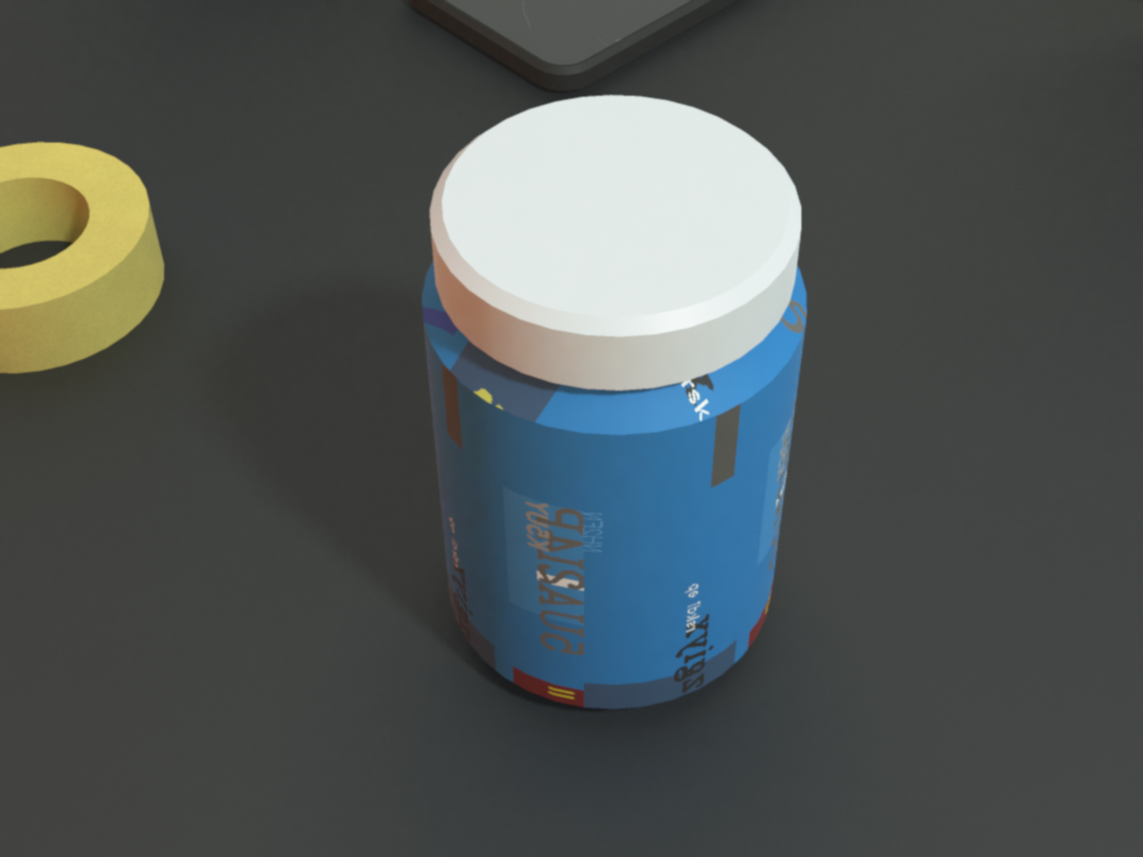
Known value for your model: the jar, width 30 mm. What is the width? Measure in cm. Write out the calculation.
Physical size: about 3.0 cm (from the question)
There's nothing to calculate: the width is 3.0 cm.
